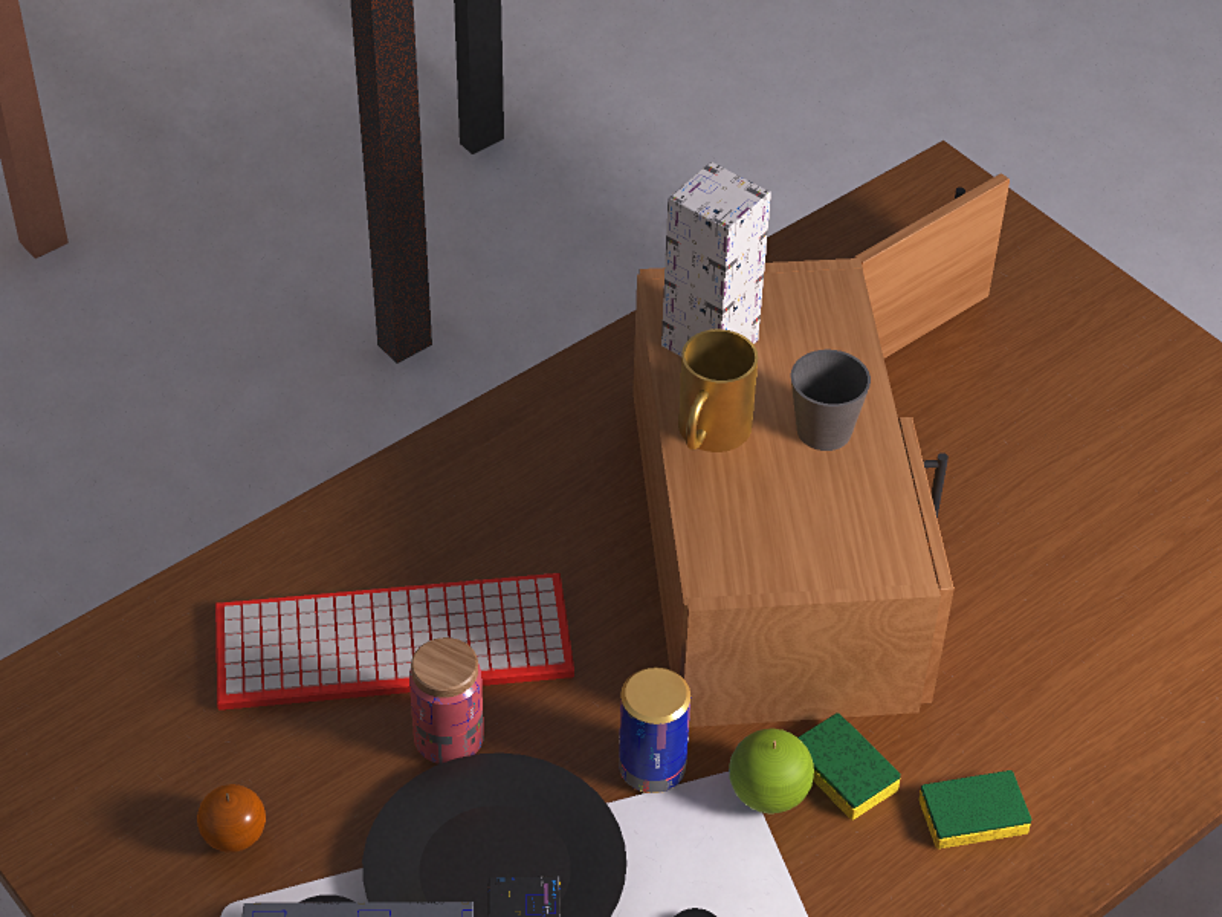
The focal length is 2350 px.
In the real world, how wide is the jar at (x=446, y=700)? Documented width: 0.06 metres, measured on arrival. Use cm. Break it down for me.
Real span ≈ 6.0 cm (your figure)
So the width is 6.0 cm.
